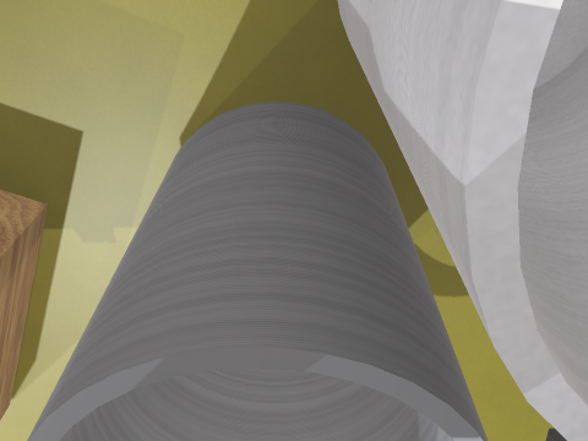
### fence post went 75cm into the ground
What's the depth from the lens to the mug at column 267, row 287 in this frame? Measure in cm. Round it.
Somewhere near 7cm.

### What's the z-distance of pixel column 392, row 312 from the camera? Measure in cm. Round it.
Close to 7cm.

